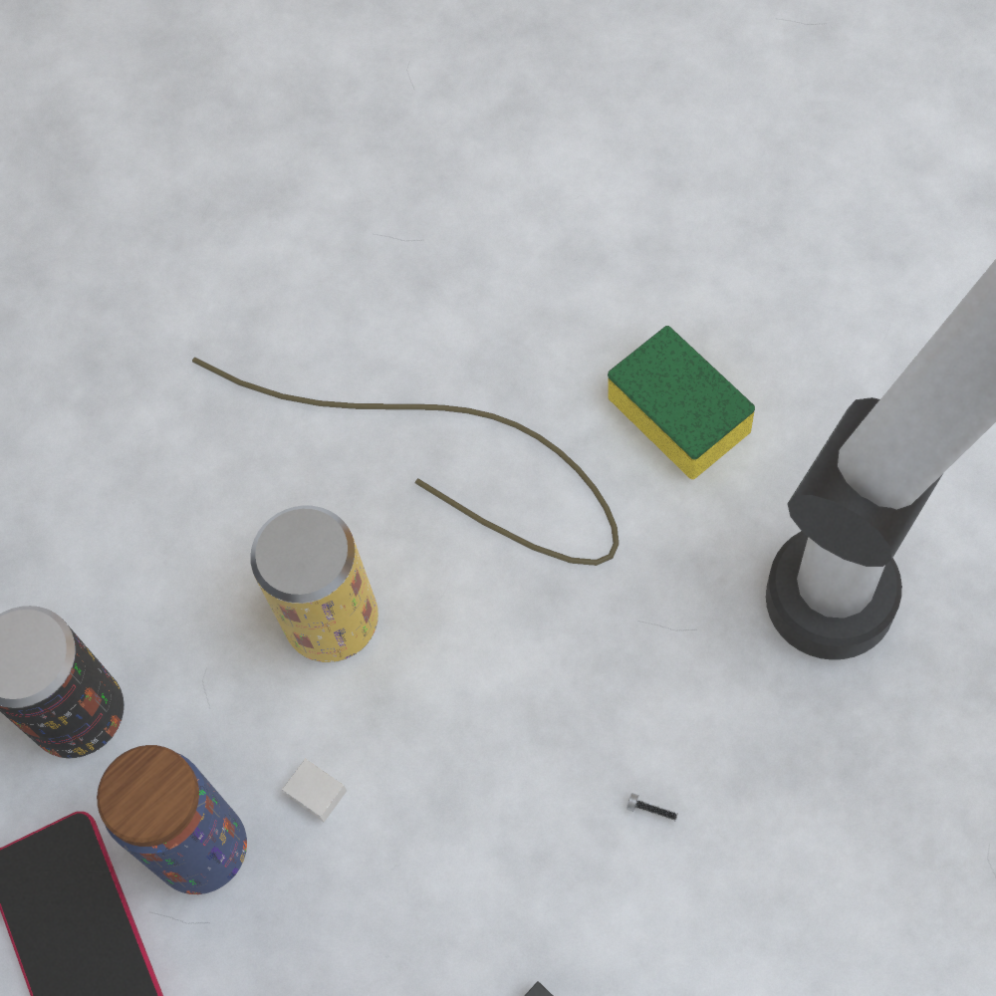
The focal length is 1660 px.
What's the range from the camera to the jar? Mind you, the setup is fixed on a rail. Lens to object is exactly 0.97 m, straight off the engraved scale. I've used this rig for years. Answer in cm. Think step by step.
Depth ≈ 97.0 cm (given)
There's nothing to calculate: the depth is 97.0 cm.
